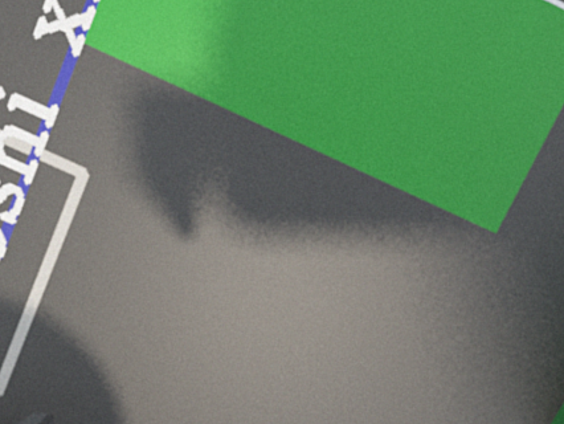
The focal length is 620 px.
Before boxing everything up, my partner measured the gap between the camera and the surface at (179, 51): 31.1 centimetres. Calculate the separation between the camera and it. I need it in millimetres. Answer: 311 mm
